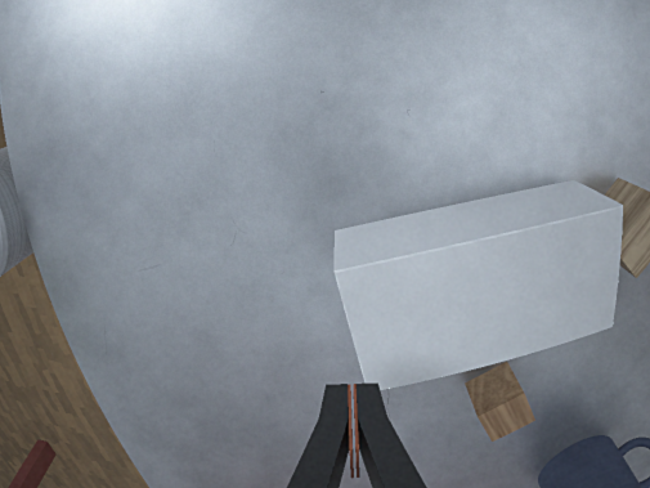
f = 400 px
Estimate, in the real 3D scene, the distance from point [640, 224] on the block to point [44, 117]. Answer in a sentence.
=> In the real scene, point [640, 224] on the block and point [44, 117] are separated by 0.357 metres, point to point.
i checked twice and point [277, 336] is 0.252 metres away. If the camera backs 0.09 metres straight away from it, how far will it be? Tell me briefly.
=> That comes to 0.342 metres.
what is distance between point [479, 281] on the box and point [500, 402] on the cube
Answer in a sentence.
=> The vector from point [479, 281] on the box to point [500, 402] on the cube has a length of 0.111 metres.
